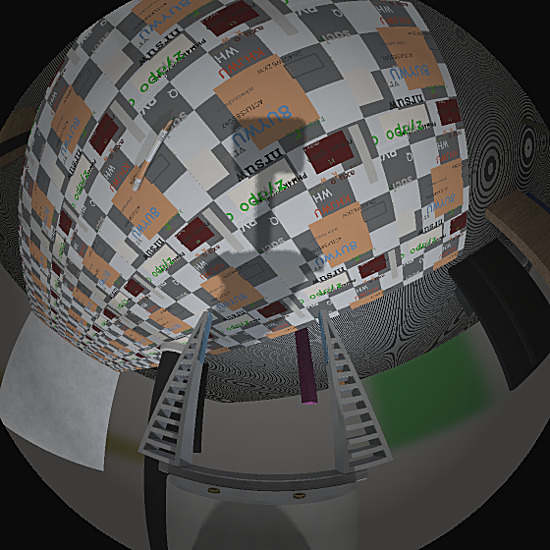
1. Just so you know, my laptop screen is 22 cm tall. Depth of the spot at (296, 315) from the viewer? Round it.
The camera is 31 cm from the spot at (296, 315).
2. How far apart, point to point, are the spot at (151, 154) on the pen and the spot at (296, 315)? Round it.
It comes to 29 cm.
